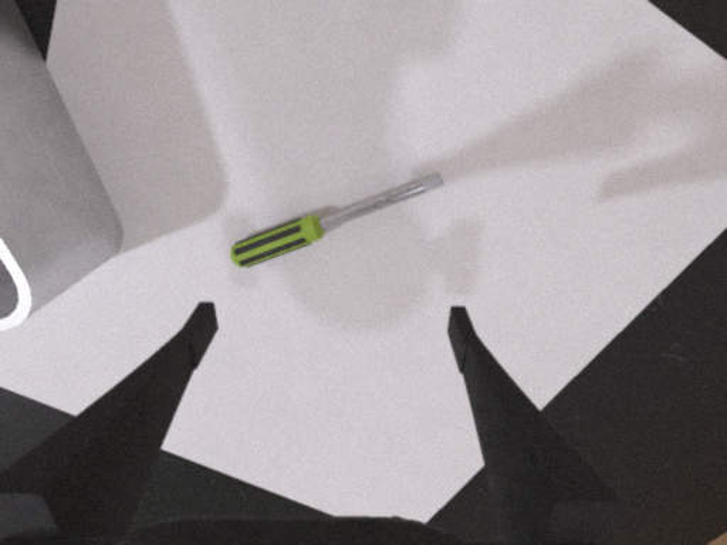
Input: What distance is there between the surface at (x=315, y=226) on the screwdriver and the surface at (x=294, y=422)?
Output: 160 mm
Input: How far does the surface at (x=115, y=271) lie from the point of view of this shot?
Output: 258 mm
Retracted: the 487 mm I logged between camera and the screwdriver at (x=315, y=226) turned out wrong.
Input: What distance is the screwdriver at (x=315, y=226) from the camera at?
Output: 225 mm
